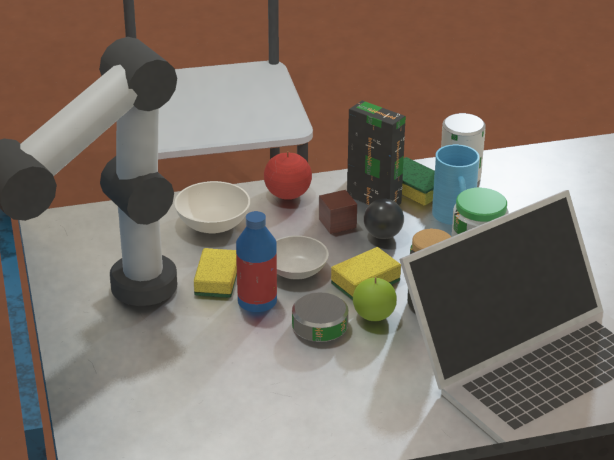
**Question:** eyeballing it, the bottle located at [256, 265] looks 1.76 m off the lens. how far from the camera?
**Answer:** Approximately 2.12 m.

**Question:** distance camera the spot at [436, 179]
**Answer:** Approximately 2.35 m.

